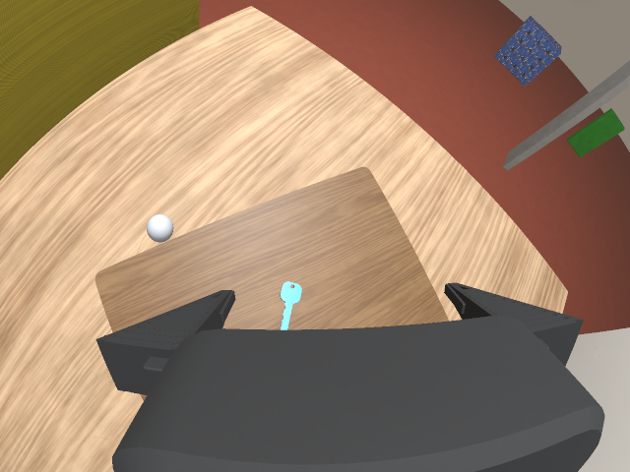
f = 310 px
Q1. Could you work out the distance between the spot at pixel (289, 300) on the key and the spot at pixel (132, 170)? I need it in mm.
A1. 212 millimetres.

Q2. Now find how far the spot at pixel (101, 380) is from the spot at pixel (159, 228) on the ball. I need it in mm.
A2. 155 millimetres.

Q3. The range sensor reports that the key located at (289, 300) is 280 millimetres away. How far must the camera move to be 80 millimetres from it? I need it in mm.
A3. 200 millimetres.

